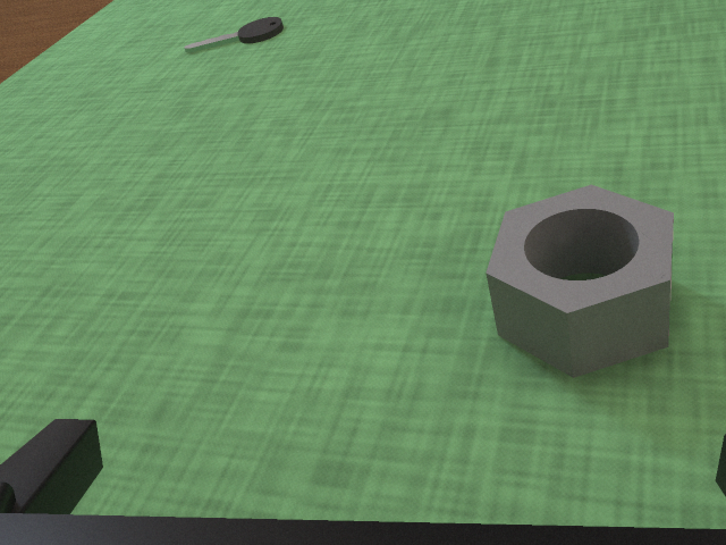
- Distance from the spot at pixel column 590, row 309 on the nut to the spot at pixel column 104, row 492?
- About 115 millimeters.
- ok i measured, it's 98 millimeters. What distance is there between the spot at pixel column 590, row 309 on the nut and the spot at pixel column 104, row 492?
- 98 millimeters.
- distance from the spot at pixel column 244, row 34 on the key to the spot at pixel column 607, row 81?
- About 165 millimeters.
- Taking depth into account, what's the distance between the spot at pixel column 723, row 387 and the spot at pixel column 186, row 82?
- About 238 millimeters.
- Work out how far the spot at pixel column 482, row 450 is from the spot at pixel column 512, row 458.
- About 6 millimeters.
